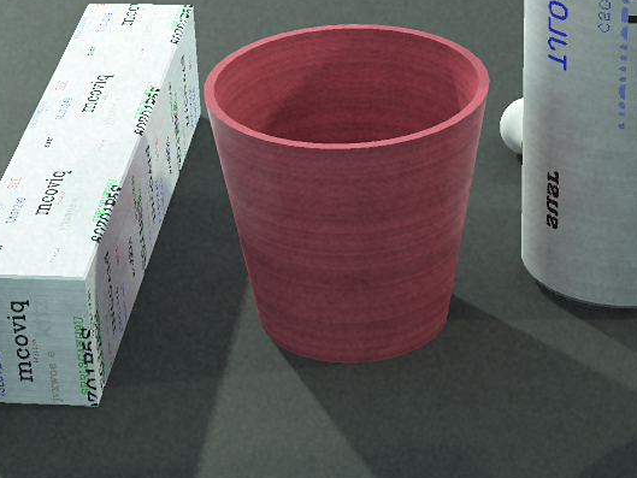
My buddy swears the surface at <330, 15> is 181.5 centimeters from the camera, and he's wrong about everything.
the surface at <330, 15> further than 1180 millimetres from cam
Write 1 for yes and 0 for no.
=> 0
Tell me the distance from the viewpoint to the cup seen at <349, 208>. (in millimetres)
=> 625
